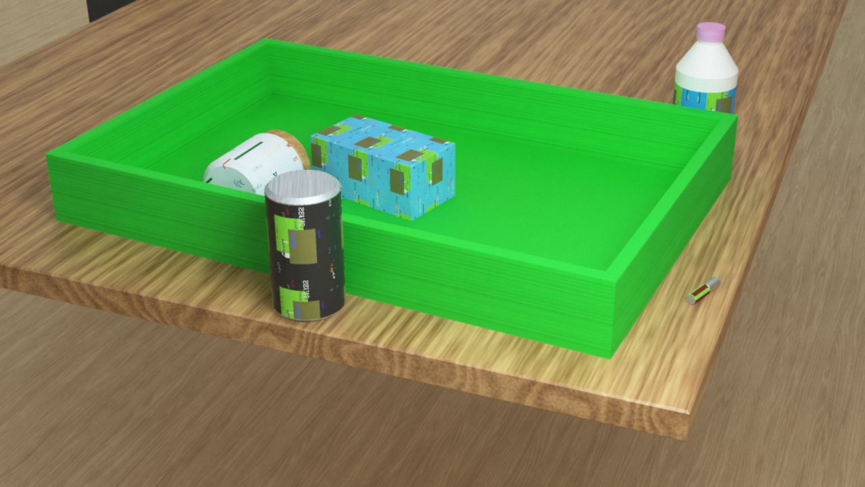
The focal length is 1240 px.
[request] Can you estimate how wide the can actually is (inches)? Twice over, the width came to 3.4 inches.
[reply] 3.4 inches
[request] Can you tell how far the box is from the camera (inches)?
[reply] 66.7 inches
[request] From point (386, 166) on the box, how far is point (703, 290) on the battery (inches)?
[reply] 18.1 inches
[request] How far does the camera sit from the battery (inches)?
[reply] 59.7 inches
